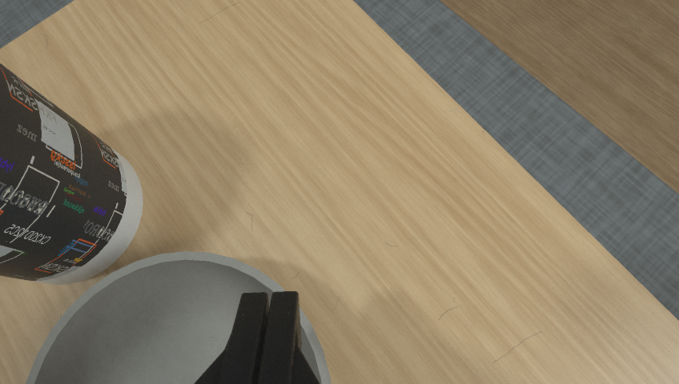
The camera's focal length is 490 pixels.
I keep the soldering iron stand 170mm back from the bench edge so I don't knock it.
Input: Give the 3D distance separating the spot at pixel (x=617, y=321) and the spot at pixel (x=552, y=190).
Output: Going straight from the spot at pixel (x=617, y=321) to the spot at pixel (x=552, y=190) covers 56mm.
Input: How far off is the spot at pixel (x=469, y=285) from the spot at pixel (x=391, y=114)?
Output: Measured in 3D, the distance from the spot at pixel (x=391, y=114) to the spot at pixel (x=469, y=285) is 81mm.
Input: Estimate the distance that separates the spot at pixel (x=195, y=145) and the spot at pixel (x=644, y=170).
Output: Going straight from the spot at pixel (x=195, y=145) to the spot at pixel (x=644, y=170) covers 193mm.
